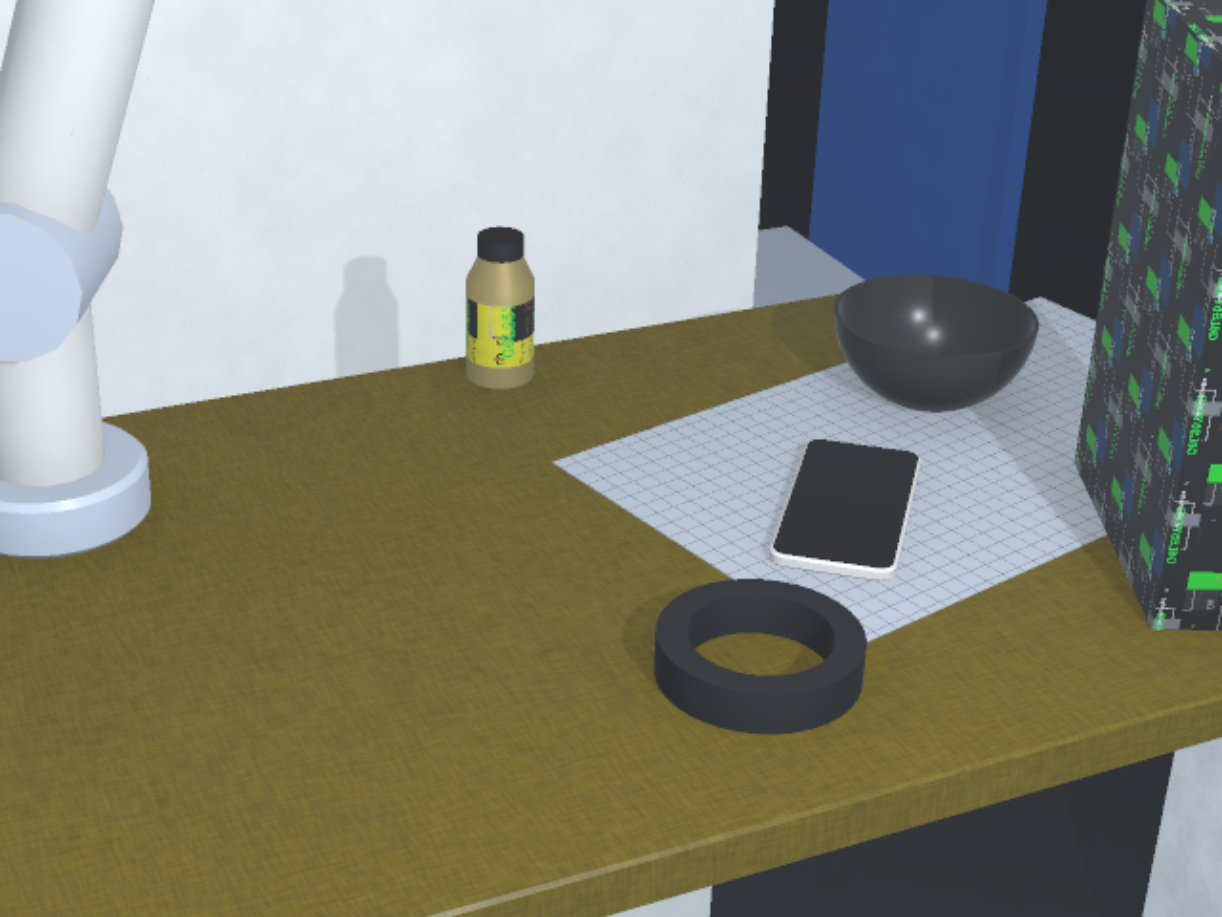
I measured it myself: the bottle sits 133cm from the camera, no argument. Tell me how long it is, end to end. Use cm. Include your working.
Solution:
Distance = 133.0 cm (given)
Opposite edges: (500, 228), (500, 386)
Size in pixels = 386 − 228 = 158 px
Focal length ≈ 2050 px
True size = distance × size in pixels ÷ focal length = 133.0 × 158 ÷ 2050 = 10.3 cm
